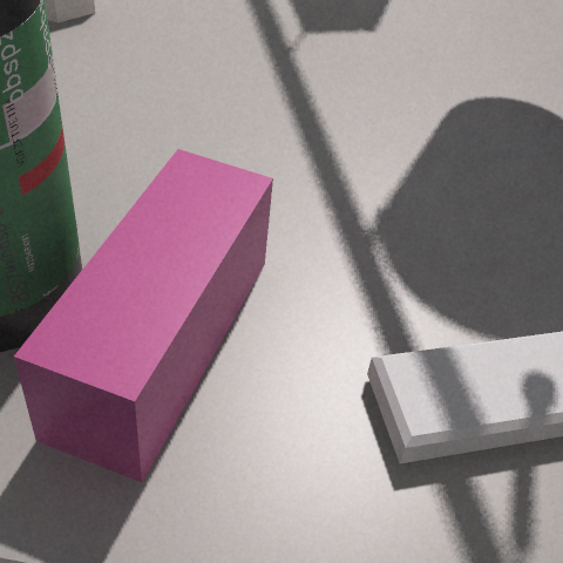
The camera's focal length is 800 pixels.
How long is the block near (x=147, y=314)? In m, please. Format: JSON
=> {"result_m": 0.093}
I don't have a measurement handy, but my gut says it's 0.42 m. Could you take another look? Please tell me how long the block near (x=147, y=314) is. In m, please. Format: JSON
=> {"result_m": 0.093}
